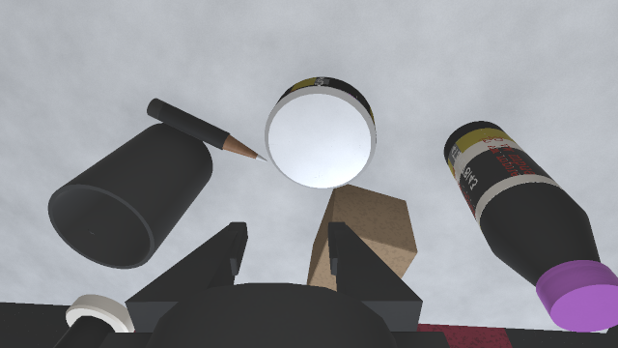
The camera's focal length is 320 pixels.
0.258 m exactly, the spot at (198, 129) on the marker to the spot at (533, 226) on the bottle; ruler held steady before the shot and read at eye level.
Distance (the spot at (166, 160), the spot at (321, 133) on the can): 0.129 m.
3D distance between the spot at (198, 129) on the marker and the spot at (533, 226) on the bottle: 0.258 m.
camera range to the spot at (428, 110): 0.27 m.
